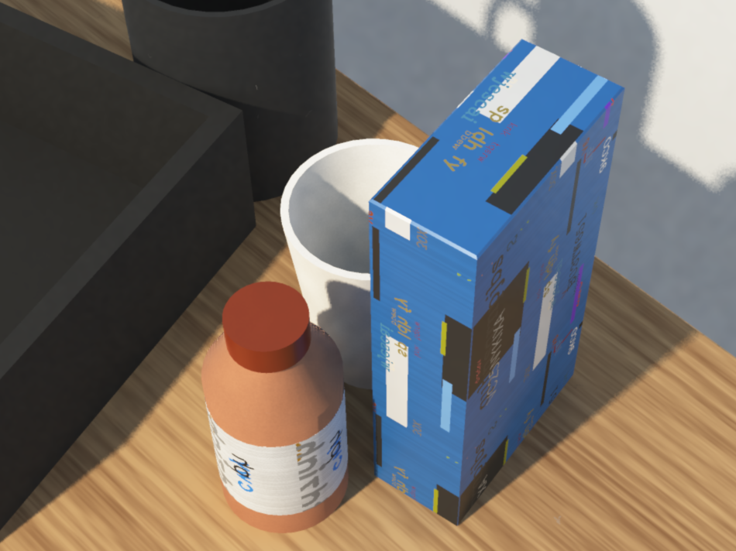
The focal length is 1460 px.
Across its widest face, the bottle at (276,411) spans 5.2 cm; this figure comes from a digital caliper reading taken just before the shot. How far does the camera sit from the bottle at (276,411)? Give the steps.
True size = 5.2 cm (as stated)
Endpoints: (207, 412), (345, 402)
Size in pixels = √((345 - 207)² + (412 - 402)²) = 138 px
Distance = focal length · true size / size in pixels = 1460 · 5.2 / 138 = 55.0 cm
